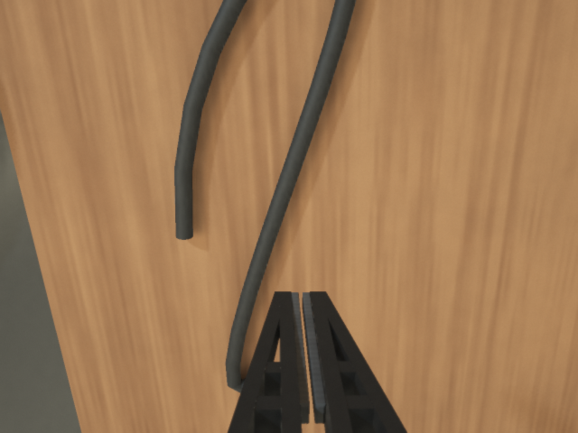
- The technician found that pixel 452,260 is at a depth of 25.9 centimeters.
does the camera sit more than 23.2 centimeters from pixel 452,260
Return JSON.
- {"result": true}
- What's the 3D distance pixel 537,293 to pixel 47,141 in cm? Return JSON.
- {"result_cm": 28.5}
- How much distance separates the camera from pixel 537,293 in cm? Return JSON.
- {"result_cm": 26.6}
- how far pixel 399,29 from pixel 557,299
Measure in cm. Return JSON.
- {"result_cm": 18.1}
